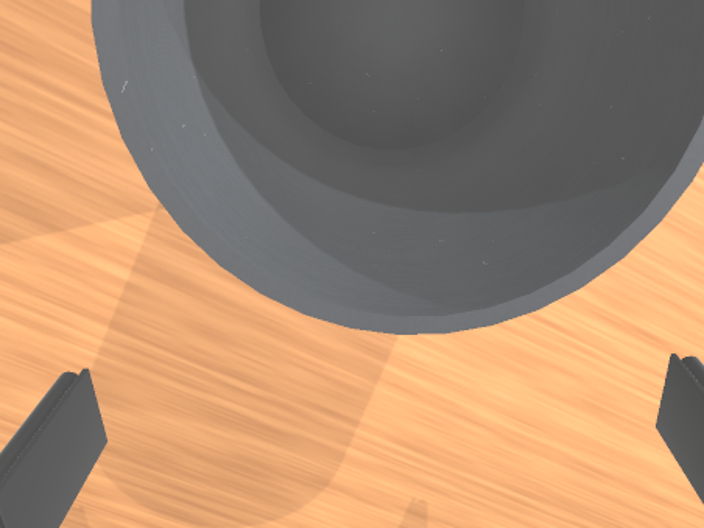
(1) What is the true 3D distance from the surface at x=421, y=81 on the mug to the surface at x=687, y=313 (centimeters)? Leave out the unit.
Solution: 12.3
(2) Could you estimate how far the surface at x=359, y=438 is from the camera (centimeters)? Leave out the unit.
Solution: 23.3
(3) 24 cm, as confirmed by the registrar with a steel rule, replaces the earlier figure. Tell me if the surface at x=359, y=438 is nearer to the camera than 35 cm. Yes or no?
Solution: Yes.
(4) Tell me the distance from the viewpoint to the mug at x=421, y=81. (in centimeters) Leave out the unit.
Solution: 18.2
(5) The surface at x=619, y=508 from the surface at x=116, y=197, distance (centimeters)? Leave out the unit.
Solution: 22.9
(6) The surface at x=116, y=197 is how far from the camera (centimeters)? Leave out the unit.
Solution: 20.3
